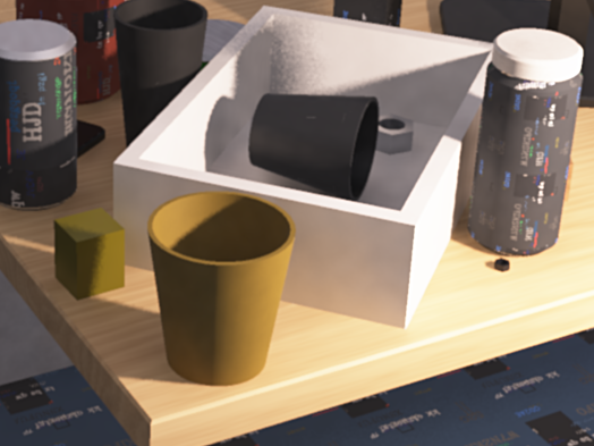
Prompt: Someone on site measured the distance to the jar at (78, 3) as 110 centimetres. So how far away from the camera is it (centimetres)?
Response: 110 centimetres

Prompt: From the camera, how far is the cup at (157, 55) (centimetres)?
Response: 102.3 centimetres

